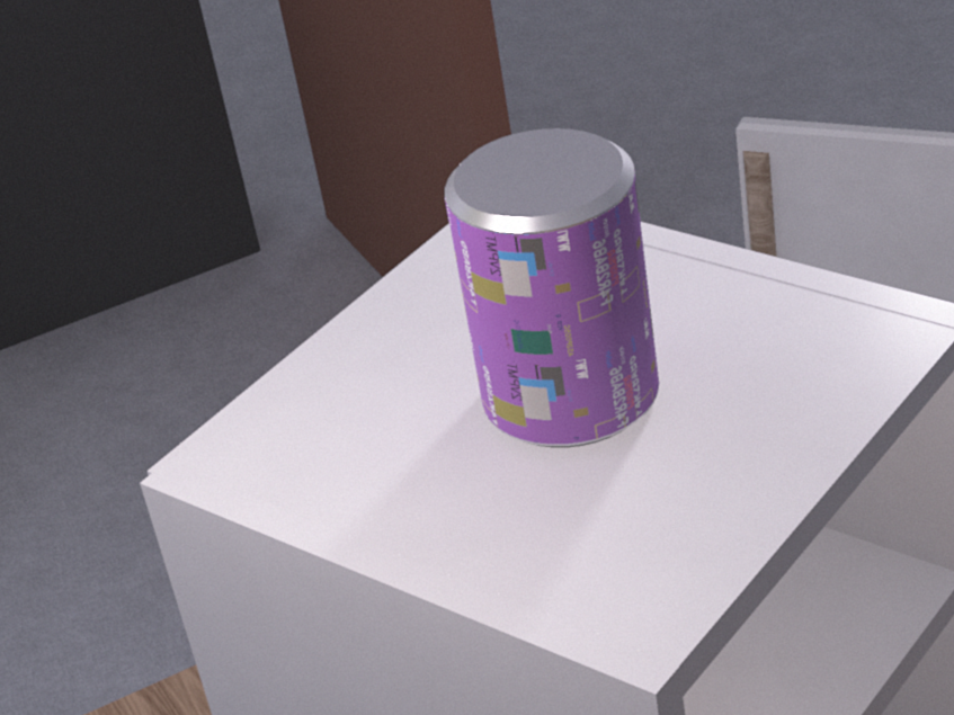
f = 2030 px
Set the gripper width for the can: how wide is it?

7.2 cm

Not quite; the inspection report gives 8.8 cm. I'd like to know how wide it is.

8.8 cm

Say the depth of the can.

93.4 cm

